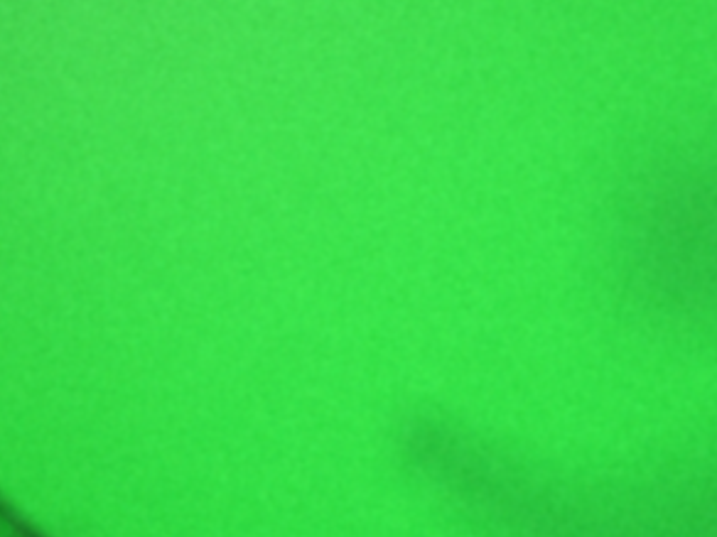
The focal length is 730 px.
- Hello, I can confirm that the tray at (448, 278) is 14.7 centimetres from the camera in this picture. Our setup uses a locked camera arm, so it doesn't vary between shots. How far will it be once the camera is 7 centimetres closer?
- 7.7 centimetres
